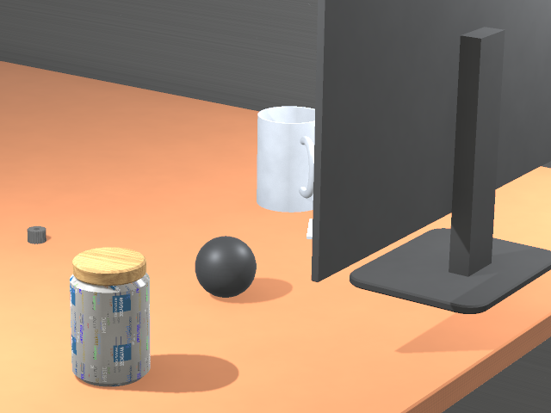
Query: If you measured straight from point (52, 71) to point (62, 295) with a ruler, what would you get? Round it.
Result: 102 centimeters
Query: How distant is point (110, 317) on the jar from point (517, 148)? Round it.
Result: 62 centimeters
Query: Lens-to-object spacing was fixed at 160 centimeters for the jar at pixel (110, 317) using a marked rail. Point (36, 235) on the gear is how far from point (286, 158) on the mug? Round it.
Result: 33 centimeters
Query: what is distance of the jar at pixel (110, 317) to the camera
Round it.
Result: 160 centimeters
